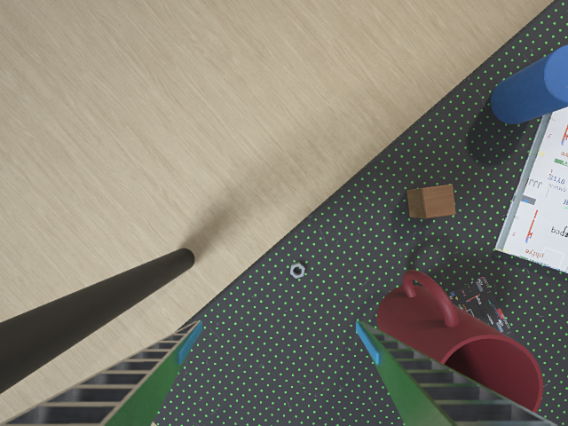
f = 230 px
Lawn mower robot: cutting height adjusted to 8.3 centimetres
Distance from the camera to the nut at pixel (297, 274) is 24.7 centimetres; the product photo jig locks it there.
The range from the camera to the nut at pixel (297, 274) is 24.7 centimetres.
